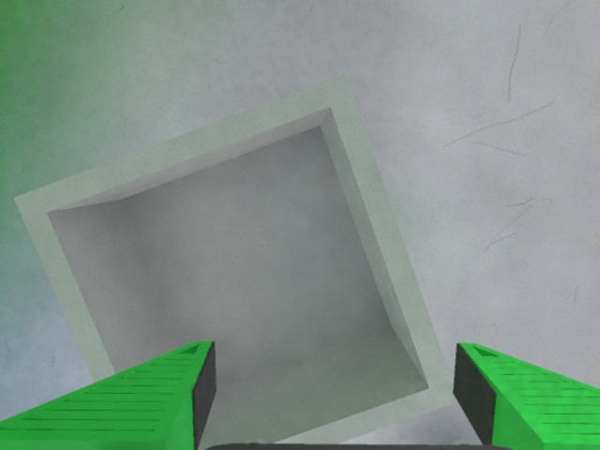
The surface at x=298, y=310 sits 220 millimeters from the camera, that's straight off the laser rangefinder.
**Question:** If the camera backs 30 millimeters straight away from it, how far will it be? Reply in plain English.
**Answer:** It works out to 250 millimeters.

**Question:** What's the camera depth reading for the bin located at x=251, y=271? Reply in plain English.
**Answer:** 218 millimeters.

